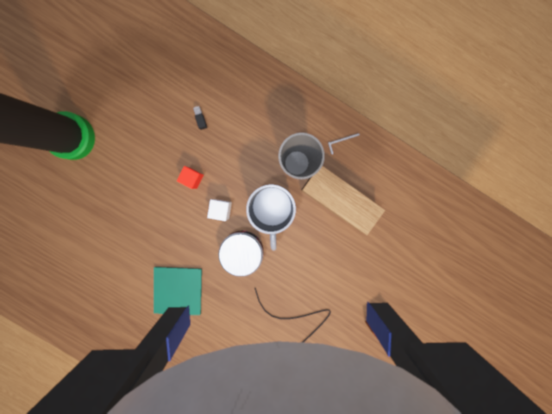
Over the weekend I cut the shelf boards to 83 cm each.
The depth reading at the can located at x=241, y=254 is 45 cm.
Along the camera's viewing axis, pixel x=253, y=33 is 111 cm out.
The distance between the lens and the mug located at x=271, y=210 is 48 cm.
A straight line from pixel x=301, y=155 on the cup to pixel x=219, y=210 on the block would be 19 cm long.
